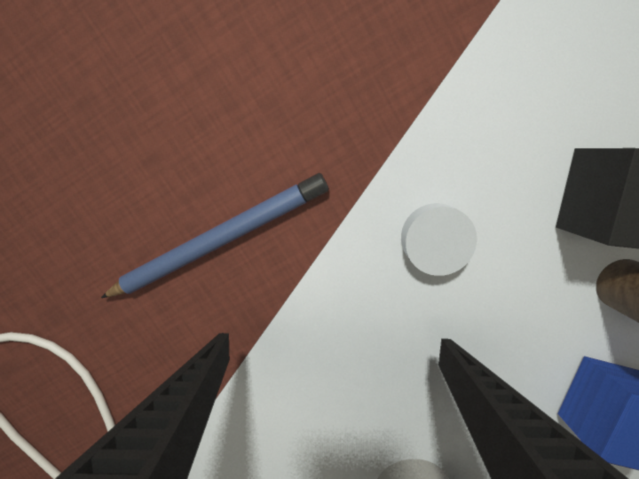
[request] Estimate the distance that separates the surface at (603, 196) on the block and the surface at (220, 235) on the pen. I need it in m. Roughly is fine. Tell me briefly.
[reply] Estimated: 0.17 metres.
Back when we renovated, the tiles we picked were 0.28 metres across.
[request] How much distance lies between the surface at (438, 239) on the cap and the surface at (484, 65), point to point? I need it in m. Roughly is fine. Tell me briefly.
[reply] Close to 0.08 metres.
